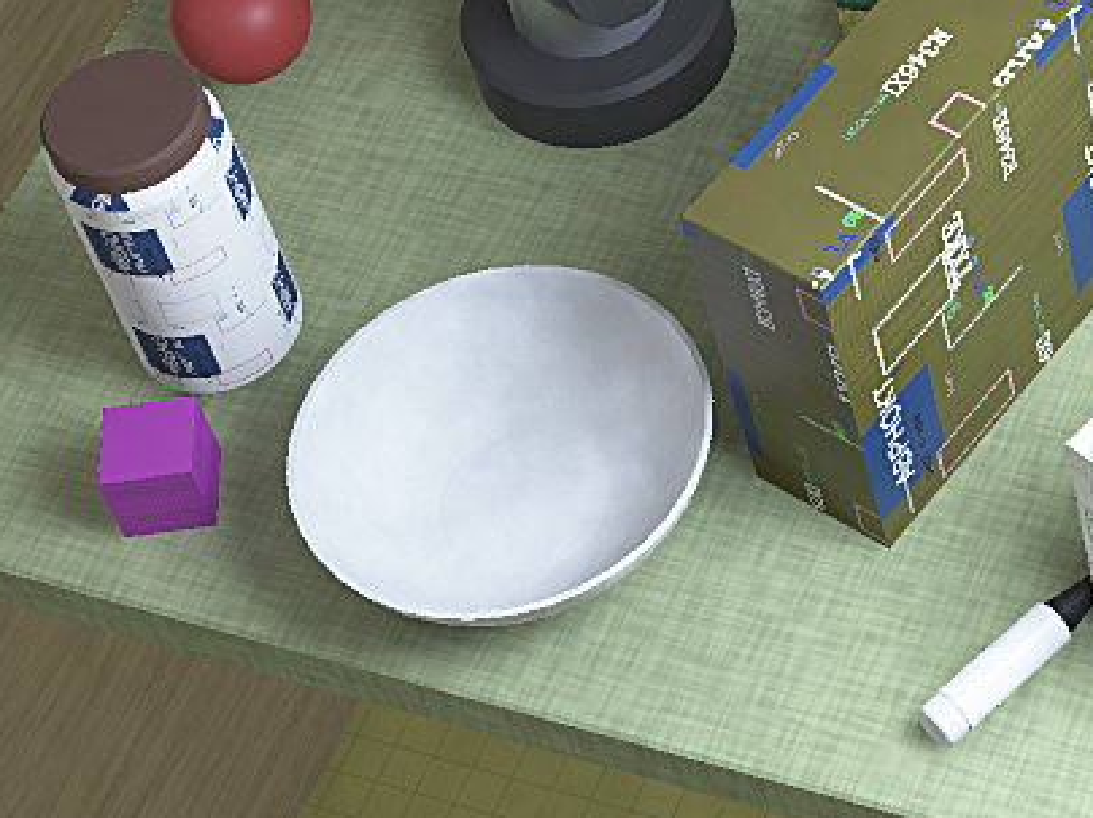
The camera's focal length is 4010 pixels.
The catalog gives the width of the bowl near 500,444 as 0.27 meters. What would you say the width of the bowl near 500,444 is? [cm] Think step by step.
Physical span ~ 27.0 cm (from the question)
There's nothing to calculate: the width is 27.0 cm.
